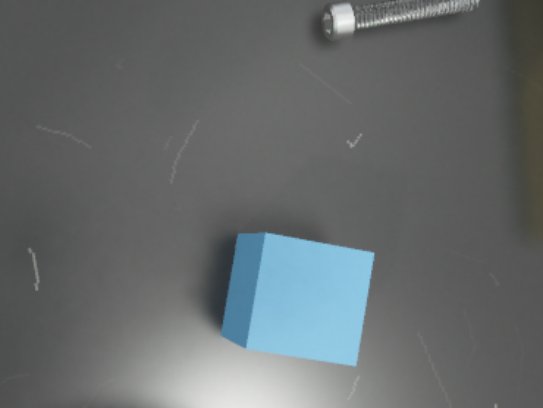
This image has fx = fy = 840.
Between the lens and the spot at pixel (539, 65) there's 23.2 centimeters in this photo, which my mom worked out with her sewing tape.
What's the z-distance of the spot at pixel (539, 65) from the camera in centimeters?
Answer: 23.2 centimeters
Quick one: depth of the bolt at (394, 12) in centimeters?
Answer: approximately 21.3 centimeters
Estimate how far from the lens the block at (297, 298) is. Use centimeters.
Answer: approximately 18.4 centimeters
